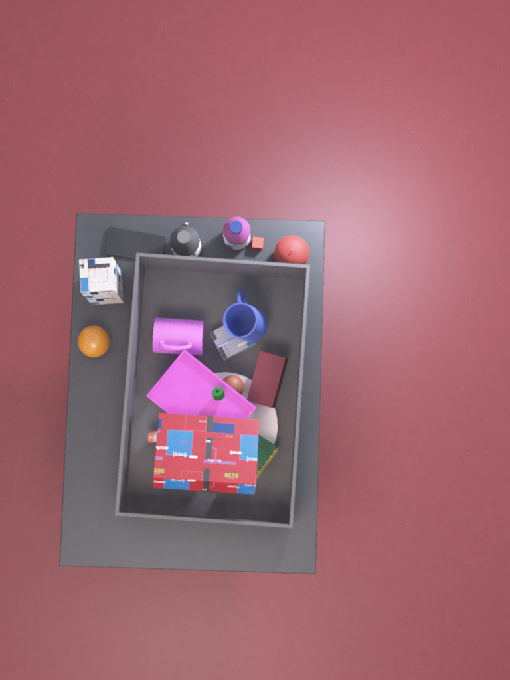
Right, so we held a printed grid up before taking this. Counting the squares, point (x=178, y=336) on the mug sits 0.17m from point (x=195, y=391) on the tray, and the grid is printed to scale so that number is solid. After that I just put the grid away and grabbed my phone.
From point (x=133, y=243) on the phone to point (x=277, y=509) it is 0.88m.
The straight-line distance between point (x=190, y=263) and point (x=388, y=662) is 1.64m.
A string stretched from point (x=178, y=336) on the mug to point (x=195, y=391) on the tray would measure 0.17m.
